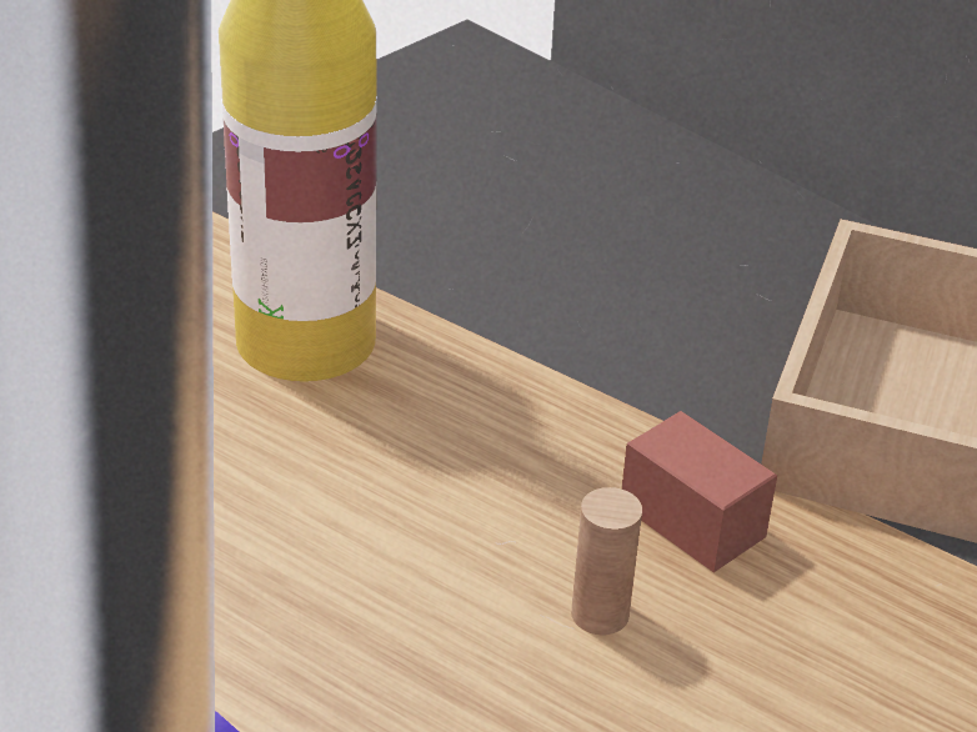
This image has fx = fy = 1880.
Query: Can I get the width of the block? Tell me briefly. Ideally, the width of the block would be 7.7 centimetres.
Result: Roughly 5.4 centimetres.
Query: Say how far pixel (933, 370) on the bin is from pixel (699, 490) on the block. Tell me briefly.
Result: Roughly 21 centimetres in a straight line.
